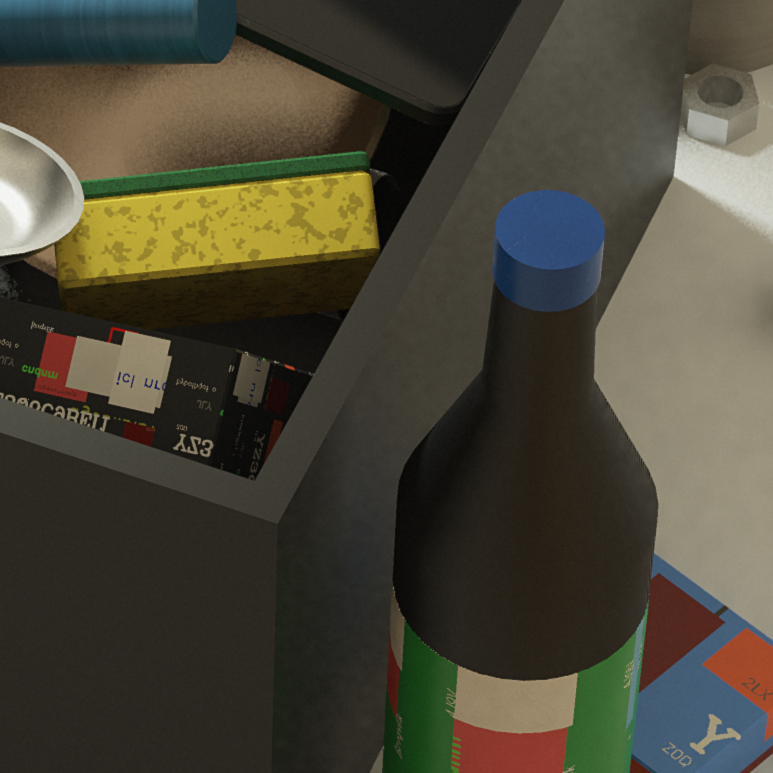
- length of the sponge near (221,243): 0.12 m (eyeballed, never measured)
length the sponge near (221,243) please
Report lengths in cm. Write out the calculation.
Distance from the camera ≈ 158.4 cm
Edge pixels: (56, 261), (376, 227)
Size in the image = √((376 - 56)² + (261 - 227)²) = 322 px
Focal length ≈ 5030 px
True size = distance from the camera · size in the image / focal length = 158.4 · 322 / 5030 = 10.1 cm
